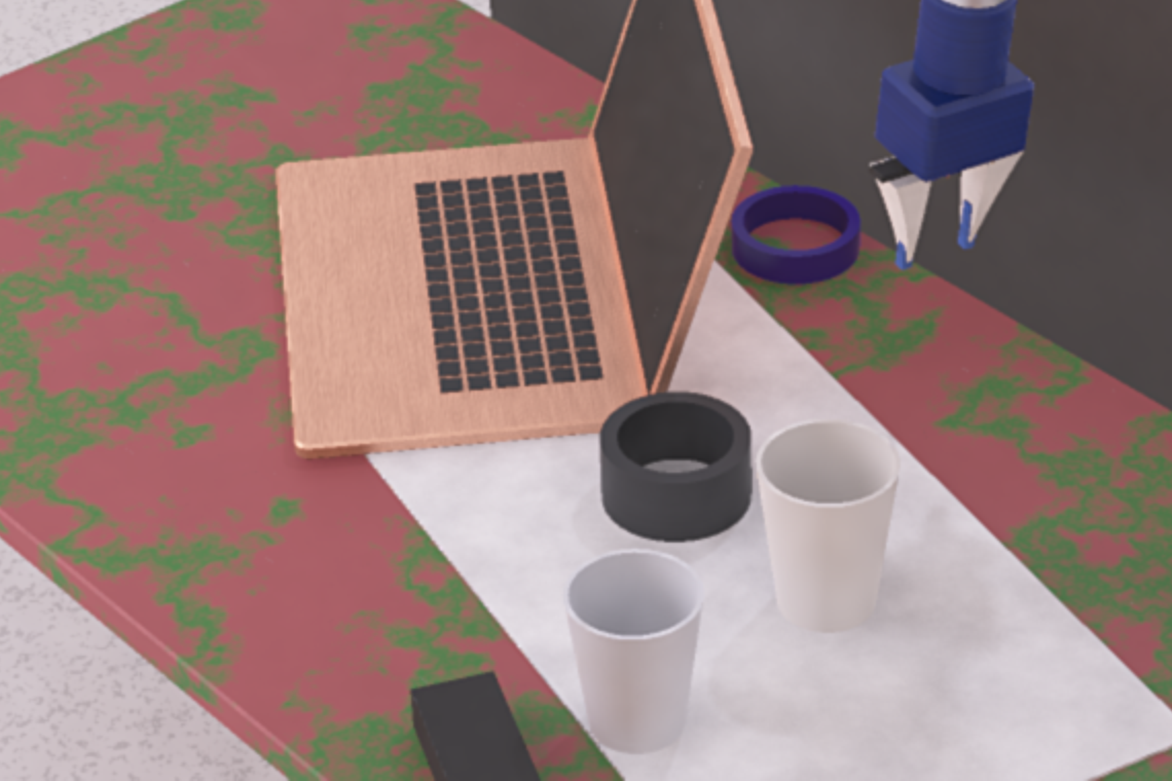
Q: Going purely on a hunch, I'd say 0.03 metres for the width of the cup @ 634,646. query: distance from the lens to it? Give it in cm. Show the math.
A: Actual span ~ 7.0 cm
Edge pixels: (574, 651), (693, 651)
Apparent span = 693 - 574 = 119 px
Focal length ~ 3510 px
Depth = focal length * actual span / apparent span = 3510 * 7.0 / 119 = 206.5 cm
